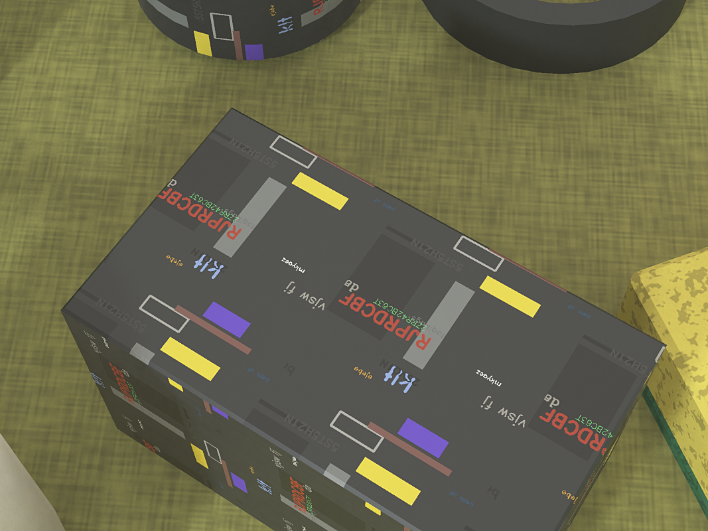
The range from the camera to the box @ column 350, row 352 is 10.7 inches.
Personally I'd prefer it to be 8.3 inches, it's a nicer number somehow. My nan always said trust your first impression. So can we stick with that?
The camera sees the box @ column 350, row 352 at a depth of 10.7 inches.
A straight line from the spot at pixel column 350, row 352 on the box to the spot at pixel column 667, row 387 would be 3.9 inches long.
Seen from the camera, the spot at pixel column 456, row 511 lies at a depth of 10 inches.
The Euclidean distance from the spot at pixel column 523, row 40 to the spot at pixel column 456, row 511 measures 7.1 inches.
